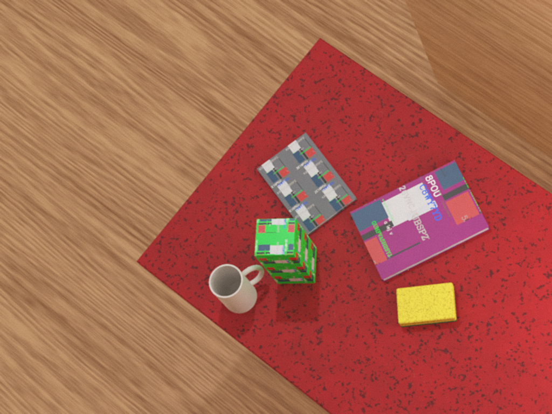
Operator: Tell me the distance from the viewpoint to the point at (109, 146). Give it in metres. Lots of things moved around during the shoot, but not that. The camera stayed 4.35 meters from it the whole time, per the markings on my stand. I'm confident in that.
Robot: The camera is 4.35 meters from the point at (109, 146).
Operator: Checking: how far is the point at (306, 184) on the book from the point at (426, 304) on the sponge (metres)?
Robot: I get 0.35 meters.
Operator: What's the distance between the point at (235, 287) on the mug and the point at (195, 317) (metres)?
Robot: Straight line: 0.76 meters.
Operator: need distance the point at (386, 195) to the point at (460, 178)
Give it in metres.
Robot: I get 0.15 meters.
